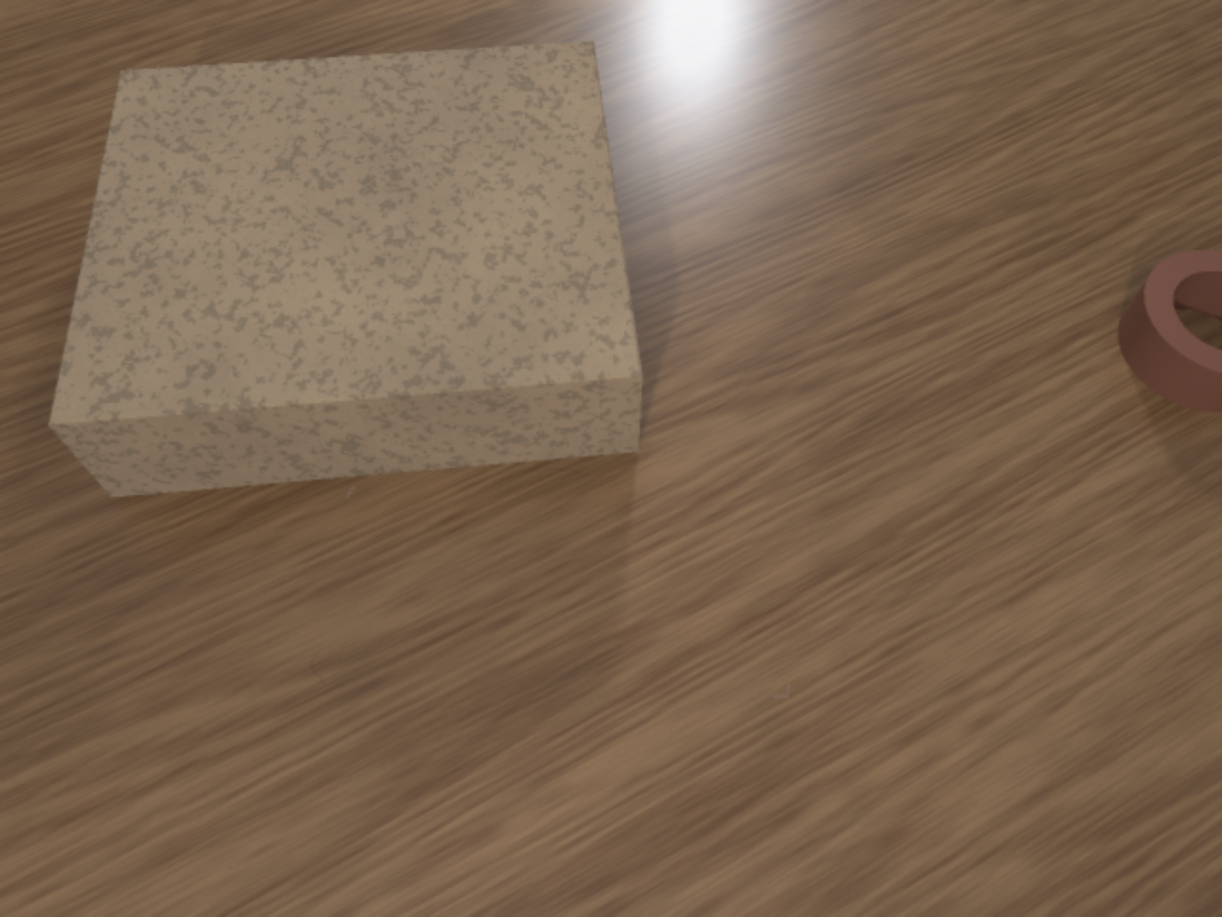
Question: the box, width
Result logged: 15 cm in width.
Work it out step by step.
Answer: True size ~ 15.0 cm, as given
So the width is 15.0 cm.
